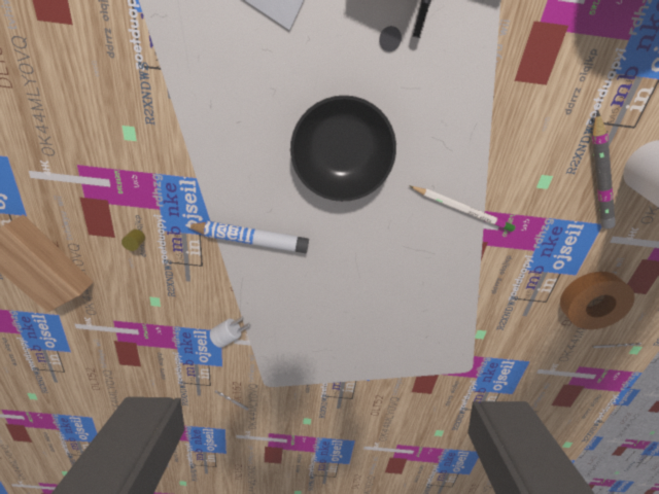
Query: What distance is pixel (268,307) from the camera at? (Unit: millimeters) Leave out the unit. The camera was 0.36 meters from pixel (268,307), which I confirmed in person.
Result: 360
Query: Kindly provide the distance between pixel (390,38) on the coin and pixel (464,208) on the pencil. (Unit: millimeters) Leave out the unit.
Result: 138
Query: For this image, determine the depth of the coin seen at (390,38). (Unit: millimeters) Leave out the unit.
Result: 244
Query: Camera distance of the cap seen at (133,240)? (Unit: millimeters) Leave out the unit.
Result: 310
